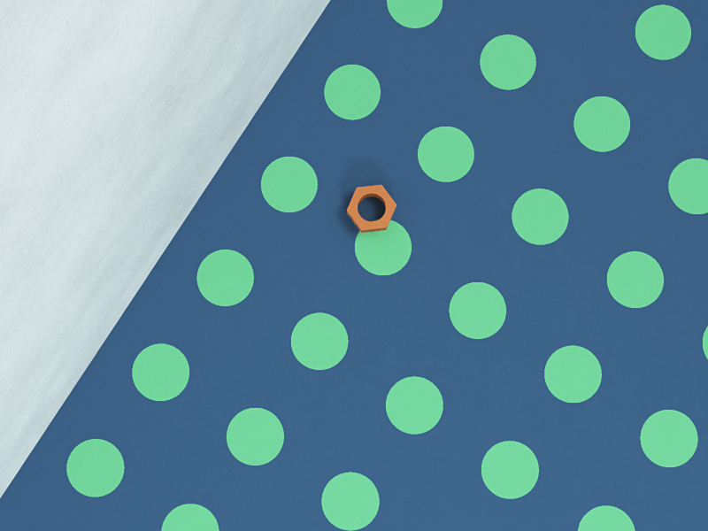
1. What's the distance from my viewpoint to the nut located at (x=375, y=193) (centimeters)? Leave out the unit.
44.9
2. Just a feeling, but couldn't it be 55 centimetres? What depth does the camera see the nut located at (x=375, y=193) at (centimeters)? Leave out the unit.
44.9
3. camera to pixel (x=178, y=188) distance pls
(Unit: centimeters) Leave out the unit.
41.7
